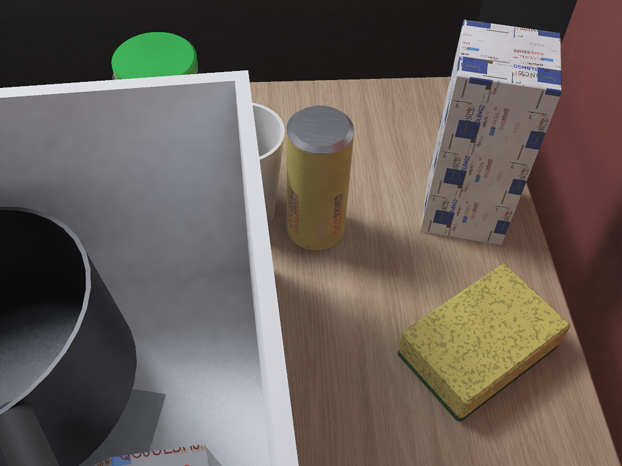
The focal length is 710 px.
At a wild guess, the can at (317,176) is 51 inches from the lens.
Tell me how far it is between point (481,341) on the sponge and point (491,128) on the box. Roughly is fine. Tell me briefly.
About 6 inches, straight-line.

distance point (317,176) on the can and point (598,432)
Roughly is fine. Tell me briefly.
They're about 12 inches apart.

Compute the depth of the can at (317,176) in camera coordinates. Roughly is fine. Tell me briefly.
The can at (317,176) sits about 22 inches away.

